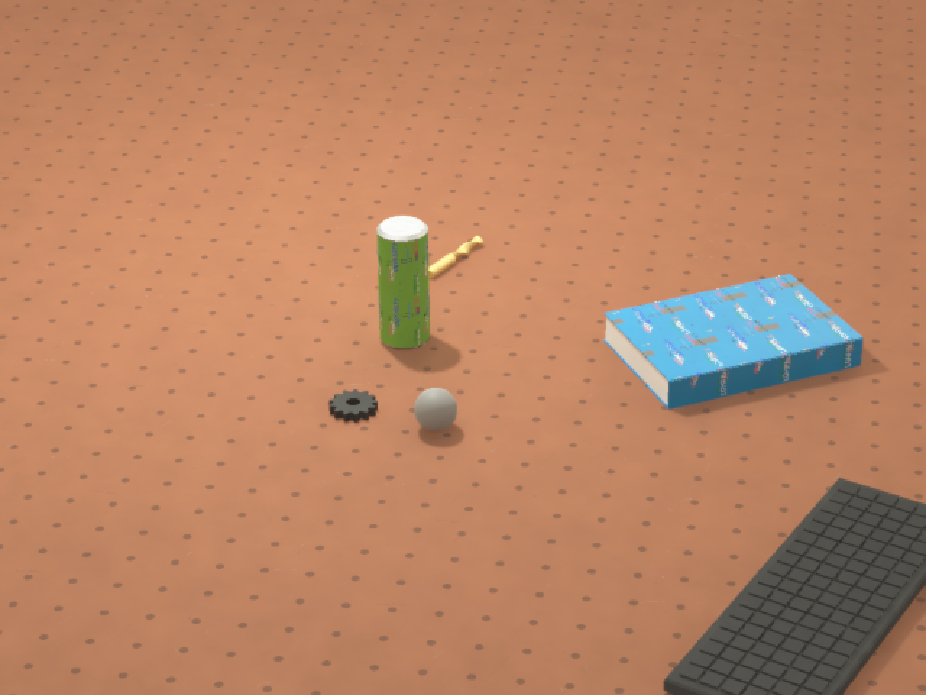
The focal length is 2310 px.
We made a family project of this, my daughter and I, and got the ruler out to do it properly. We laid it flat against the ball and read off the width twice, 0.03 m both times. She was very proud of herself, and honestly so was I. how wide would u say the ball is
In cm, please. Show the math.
True size = 3.0 cm (as stated)
There's nothing to calculate: the width is 3.0 cm.
